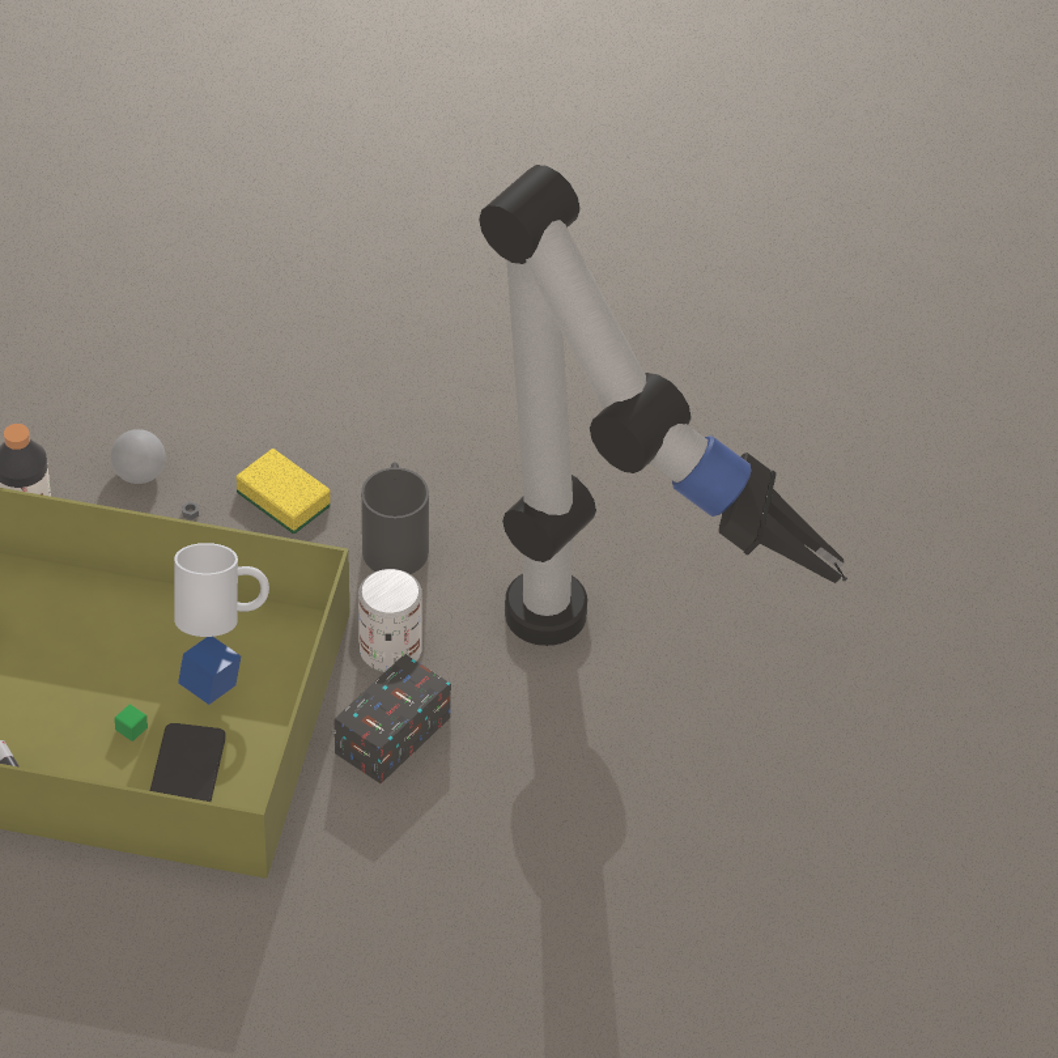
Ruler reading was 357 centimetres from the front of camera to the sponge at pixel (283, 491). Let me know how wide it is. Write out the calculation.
Depth = 357.0 cm (from the question)
Edge pixels: (266, 513), (299, 469)
Size in pixels = √((299 - 266)² + (513 - 469)²) = 55 px
Focal length ≈ 4030 px
Real size = depth · size in pixels / focal length = 357.0 · 55 / 4030 = 4.9 cm
